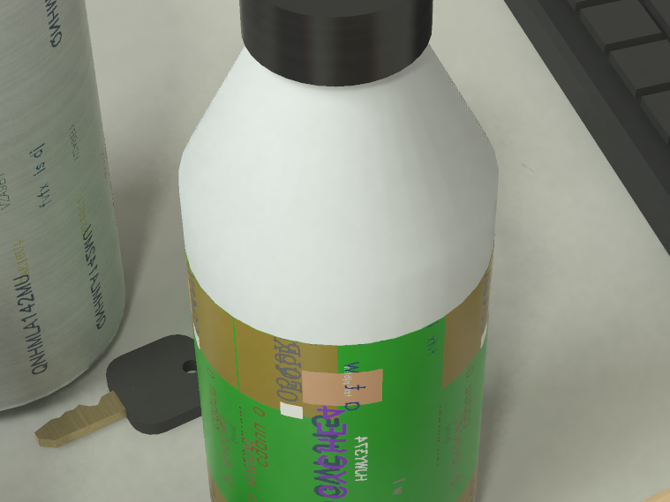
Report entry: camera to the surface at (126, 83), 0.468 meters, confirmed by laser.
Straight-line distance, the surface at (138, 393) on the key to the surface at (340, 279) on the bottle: 0.122 meters.
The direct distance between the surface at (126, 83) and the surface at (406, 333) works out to 0.202 meters.
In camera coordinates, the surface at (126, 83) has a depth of 0.468 meters.
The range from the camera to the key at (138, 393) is 0.386 meters.
